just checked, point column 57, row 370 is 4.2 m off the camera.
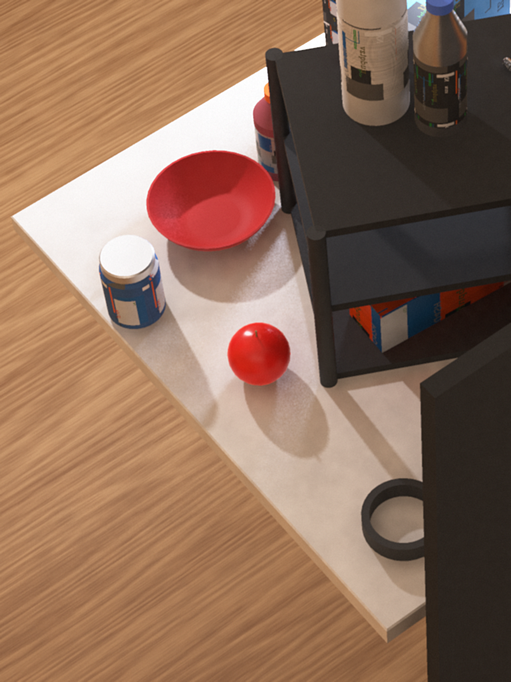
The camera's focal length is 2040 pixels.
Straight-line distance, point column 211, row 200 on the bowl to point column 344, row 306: 0.43 m.
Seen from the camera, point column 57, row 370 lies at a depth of 4.2 m.
